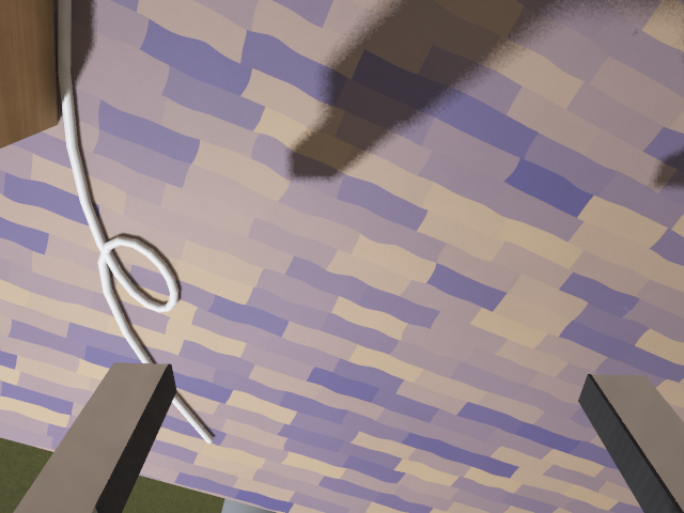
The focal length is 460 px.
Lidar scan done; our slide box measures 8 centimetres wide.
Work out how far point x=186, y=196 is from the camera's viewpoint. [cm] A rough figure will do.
18

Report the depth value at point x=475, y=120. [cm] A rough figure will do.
16

